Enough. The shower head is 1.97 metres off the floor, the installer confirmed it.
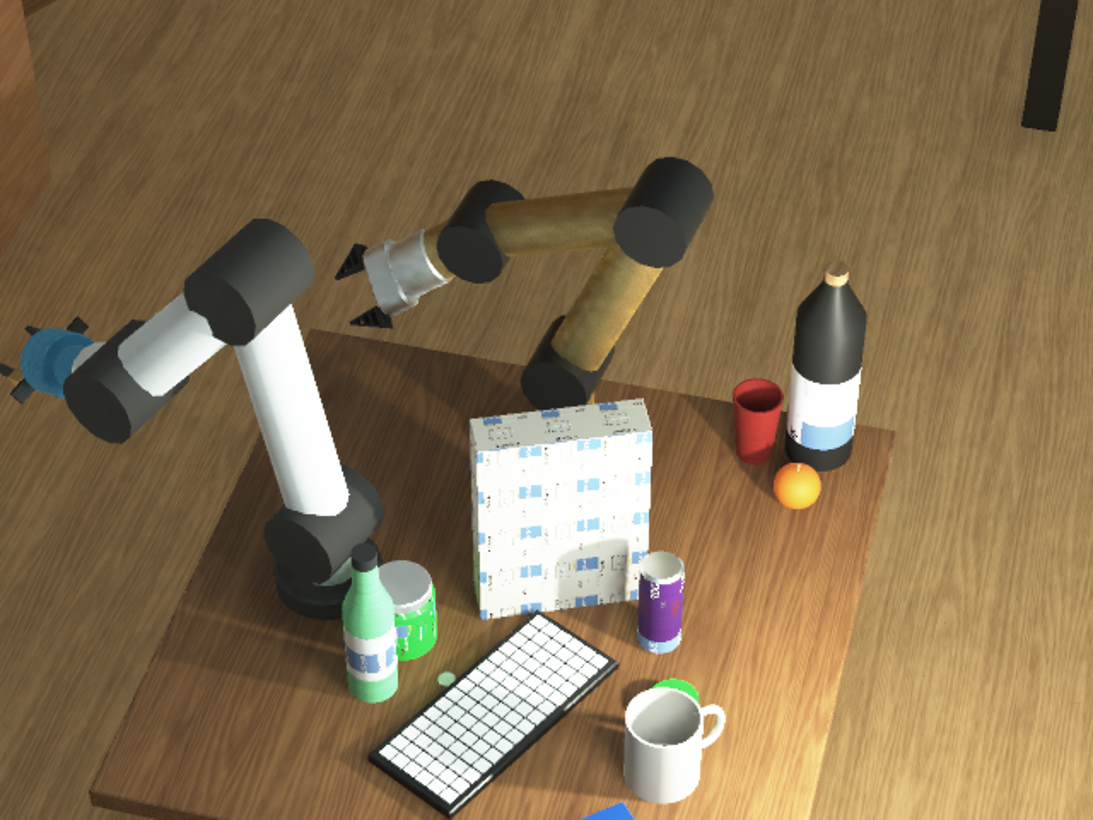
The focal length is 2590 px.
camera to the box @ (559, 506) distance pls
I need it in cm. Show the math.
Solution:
Actual span ≈ 21.0 cm
Edges: (473, 519), (648, 498)
Span in pixels = √((648 - 473)² + (519 - 498)²) = 176 px
Depth = focal length · actual span / span in pixels = 2590 · 21.0 / 176 = 309.0 cm
